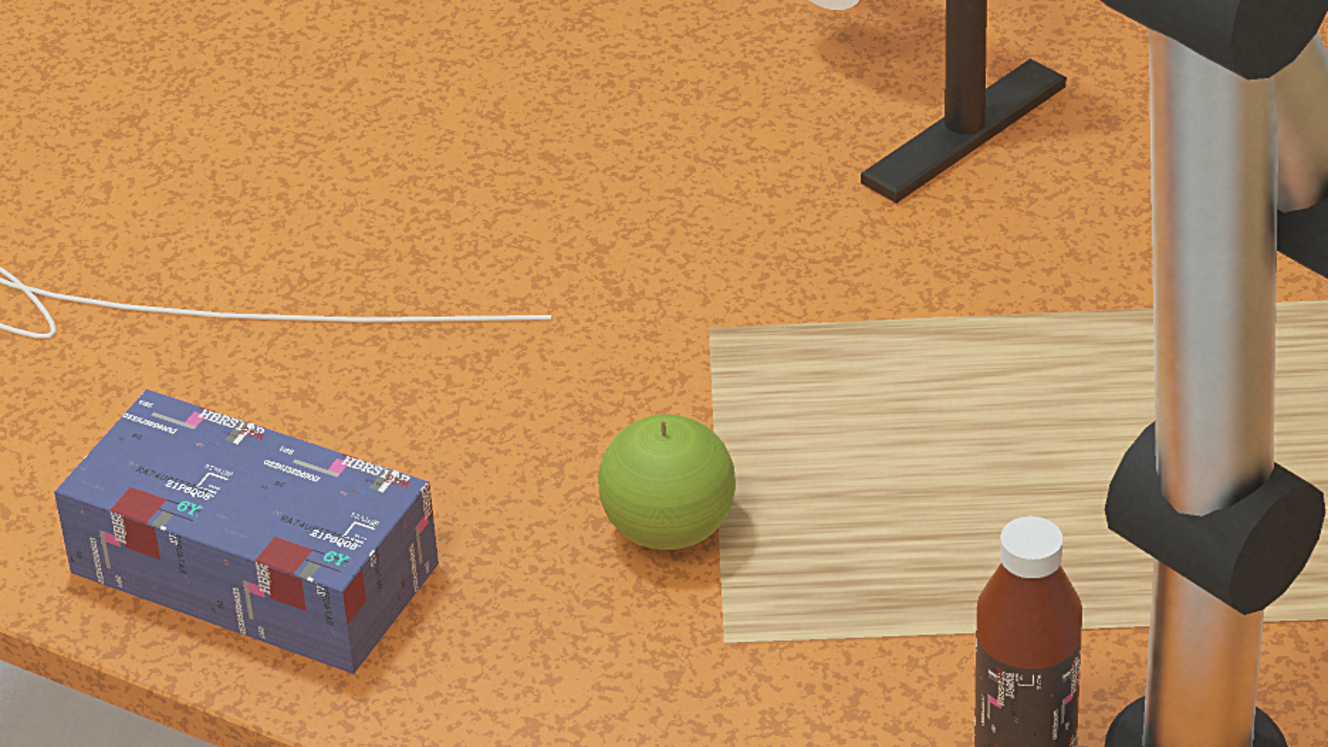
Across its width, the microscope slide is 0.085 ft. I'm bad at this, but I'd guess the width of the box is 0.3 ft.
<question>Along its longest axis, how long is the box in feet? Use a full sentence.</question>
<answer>The span of the box along its longest direction is 0.7 ft.</answer>
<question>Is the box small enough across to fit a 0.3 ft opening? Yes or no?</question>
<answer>No.</answer>
